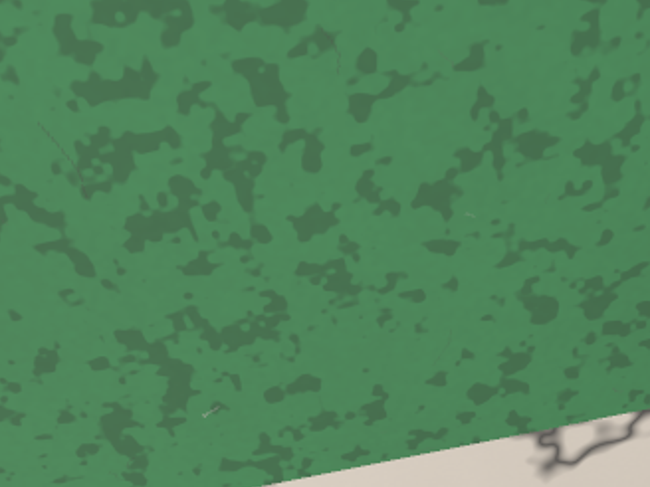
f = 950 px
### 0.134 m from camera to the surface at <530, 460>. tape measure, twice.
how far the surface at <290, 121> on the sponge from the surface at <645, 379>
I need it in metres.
0.037 m

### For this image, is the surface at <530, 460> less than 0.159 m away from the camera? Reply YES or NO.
YES

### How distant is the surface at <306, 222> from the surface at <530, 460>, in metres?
0.084 m

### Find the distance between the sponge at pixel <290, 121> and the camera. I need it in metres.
0.058 m

